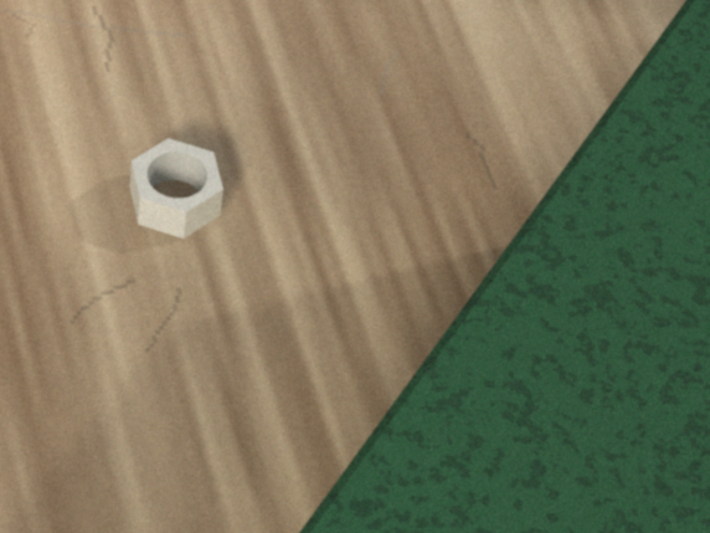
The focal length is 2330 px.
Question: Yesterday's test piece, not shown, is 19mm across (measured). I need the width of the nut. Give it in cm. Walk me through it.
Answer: Distance ≈ 26.6 cm
Edge pixels: (130, 174), (222, 202)
Apparent size = √((222 - 130)² + (202 - 174)²) = 96 px
Actual size = distance × apparent size / focal length = 26.6 × 96 / 2330 = 1.1 cm
